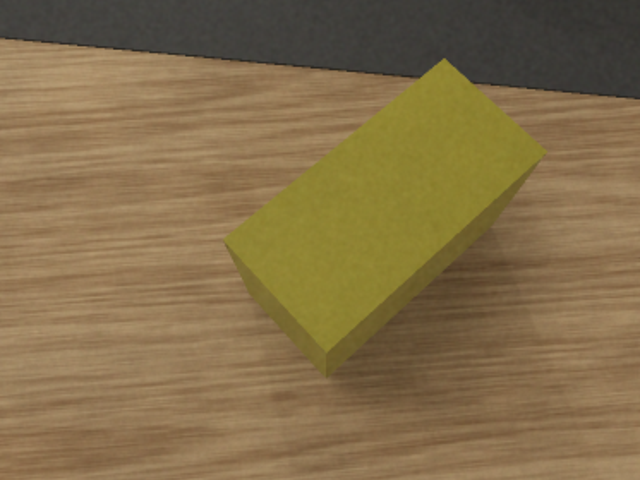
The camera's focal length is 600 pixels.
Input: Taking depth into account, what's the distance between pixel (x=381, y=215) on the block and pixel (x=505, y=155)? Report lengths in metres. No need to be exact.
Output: ~0.05 m
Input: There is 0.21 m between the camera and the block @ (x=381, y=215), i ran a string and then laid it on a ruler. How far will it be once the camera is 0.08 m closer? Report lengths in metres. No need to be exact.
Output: 0.13 m
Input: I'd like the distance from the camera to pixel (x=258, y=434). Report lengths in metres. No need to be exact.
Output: ~0.26 m
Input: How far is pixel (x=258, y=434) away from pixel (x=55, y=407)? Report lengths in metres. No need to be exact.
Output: ~0.09 m
